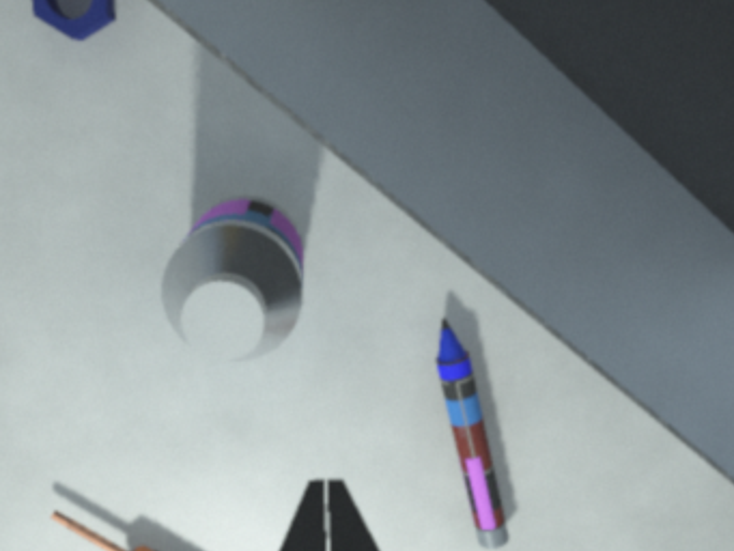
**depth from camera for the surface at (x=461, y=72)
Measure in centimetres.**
Roughly 126.7 centimetres.

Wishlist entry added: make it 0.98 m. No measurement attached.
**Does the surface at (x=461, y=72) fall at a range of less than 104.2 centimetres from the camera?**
No.

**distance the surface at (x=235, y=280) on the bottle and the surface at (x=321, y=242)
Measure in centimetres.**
Roughly 12 centimetres.

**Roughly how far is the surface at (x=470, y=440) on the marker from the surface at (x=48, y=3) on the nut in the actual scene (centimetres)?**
Roughly 28.8 centimetres.

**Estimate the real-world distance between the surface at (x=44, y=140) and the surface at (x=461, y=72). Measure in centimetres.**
Roughly 96.9 centimetres.

